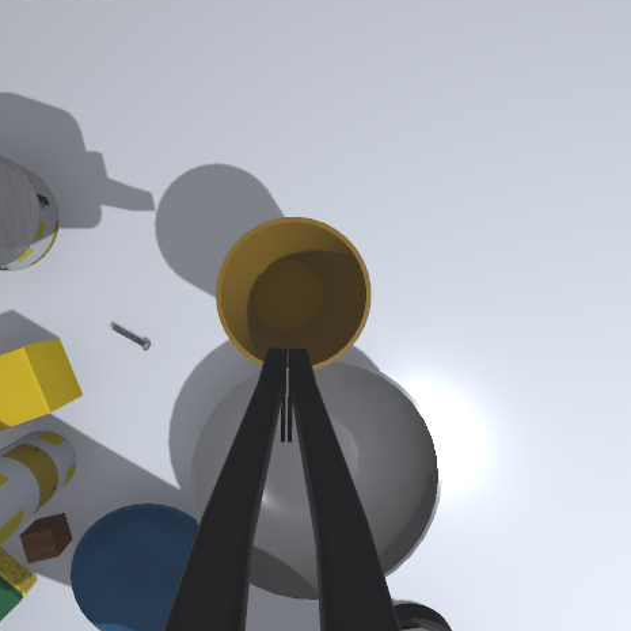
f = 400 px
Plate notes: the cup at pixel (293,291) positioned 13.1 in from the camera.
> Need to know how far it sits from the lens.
13.1 in
